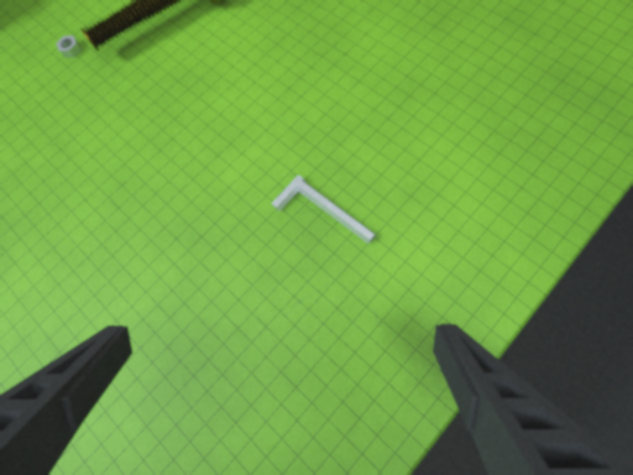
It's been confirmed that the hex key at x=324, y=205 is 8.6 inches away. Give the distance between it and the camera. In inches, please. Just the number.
8.6

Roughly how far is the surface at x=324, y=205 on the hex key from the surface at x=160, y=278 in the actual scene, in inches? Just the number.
3.9

